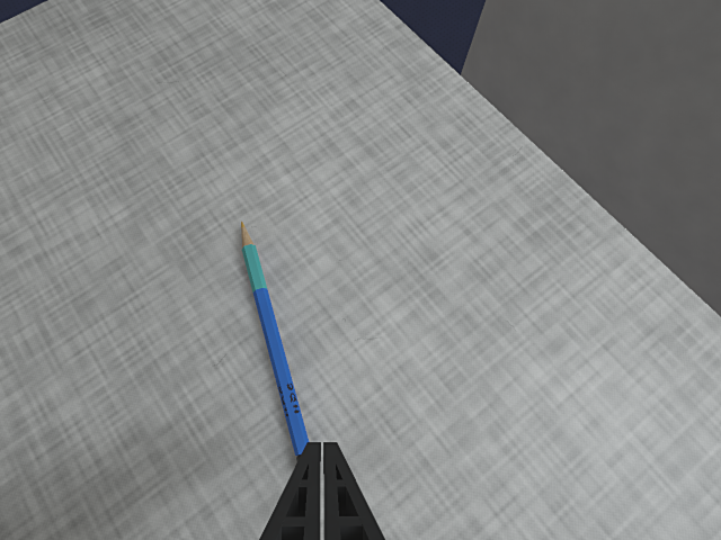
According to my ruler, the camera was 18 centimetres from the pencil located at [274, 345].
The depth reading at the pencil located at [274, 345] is 18 centimetres.
